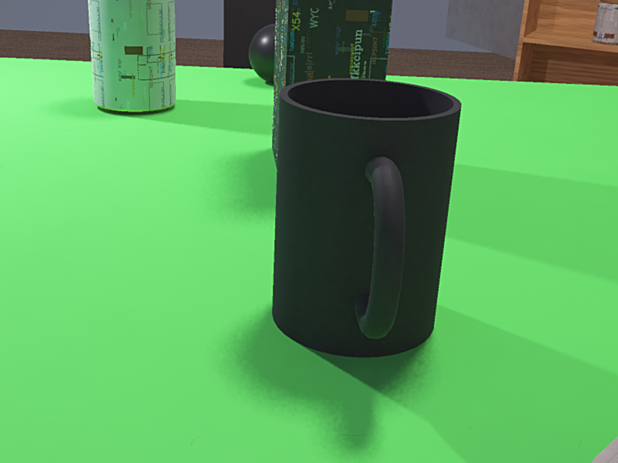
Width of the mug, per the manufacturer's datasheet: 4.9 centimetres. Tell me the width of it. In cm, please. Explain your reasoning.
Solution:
True span = 4.9 cm (from the question)
So the width is 4.9 cm.
